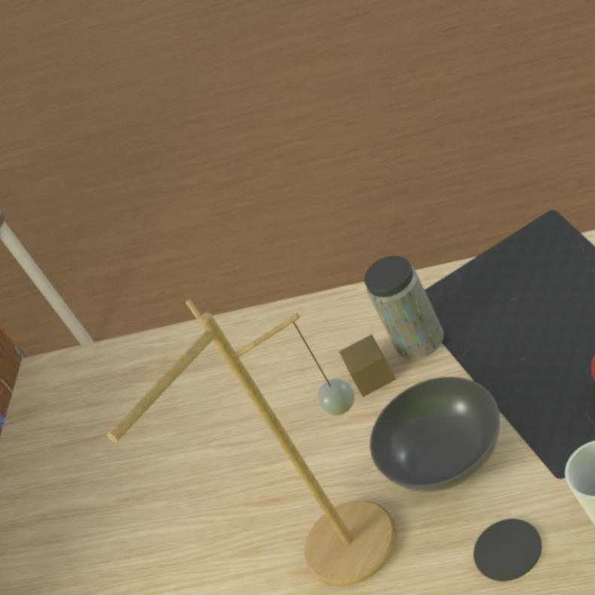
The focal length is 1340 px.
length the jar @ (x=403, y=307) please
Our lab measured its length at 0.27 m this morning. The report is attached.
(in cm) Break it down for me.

Real span = 27.0 cm (from the question)
Answer: 27.0 cm
